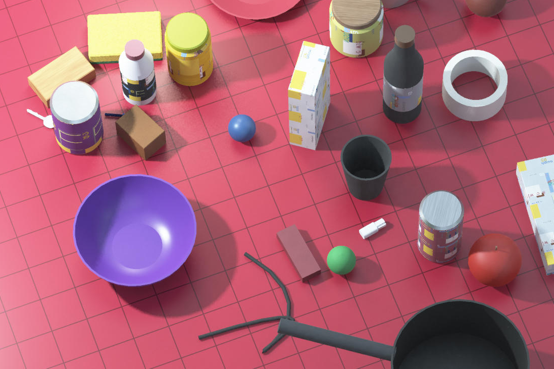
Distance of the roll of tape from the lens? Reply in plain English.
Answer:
4.61 meters from the camera.
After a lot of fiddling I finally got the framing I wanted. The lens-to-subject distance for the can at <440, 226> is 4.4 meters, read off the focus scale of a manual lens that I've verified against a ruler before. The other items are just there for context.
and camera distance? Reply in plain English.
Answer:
That's given as 4.4 meters.
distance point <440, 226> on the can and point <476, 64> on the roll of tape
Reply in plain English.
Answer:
I get 0.35 meters.
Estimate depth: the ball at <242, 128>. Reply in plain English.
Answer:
The camera is 4.57 meters from the ball at <242, 128>.
